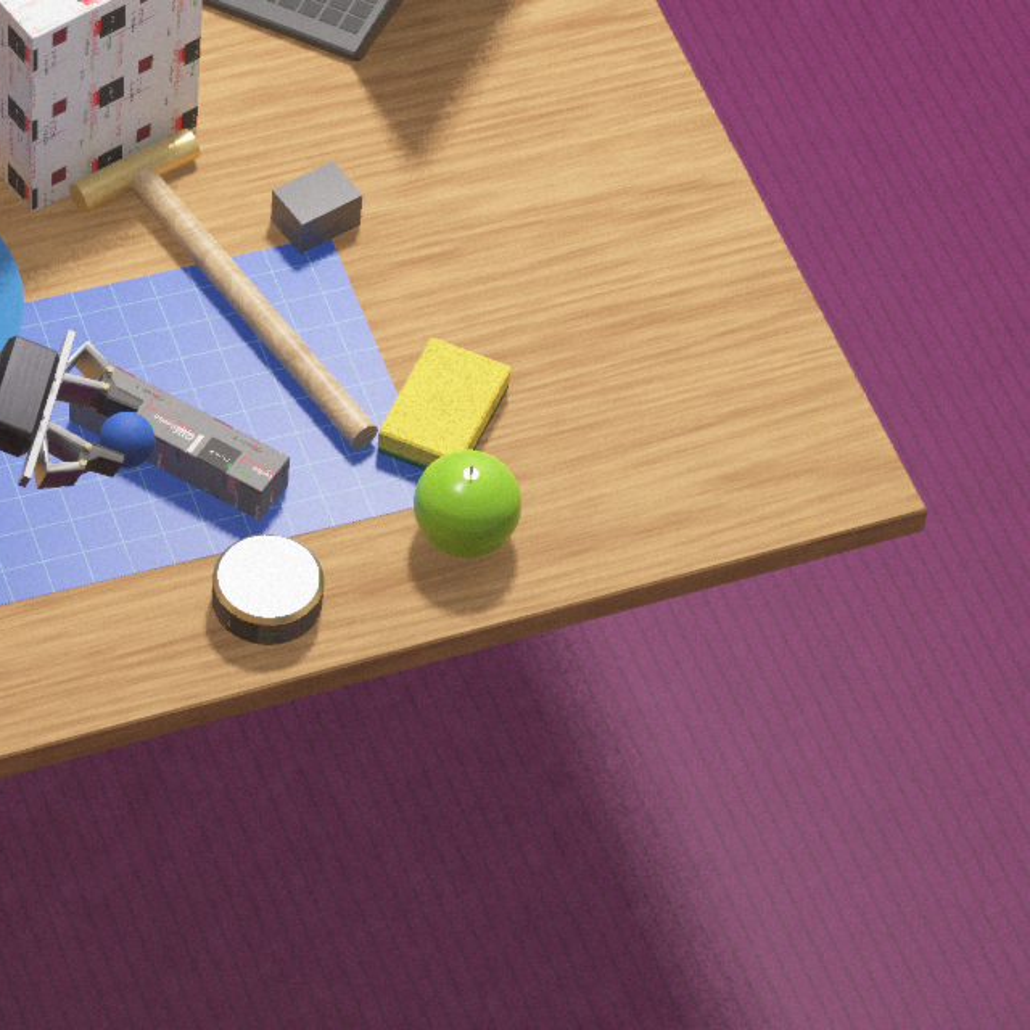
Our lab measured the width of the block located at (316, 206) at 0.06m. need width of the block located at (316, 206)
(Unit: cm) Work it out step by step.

Actual size = 6.0 cm (your figure)
Answer: 6.0 cm
